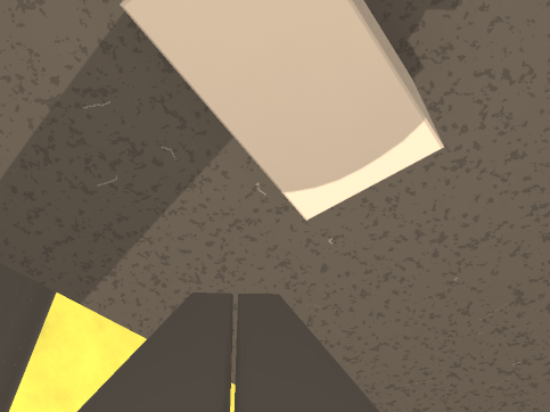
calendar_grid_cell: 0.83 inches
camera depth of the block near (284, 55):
6.3 inches
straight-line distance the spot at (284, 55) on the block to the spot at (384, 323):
7.2 inches
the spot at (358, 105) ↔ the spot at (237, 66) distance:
1.5 inches
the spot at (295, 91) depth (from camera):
6.5 inches
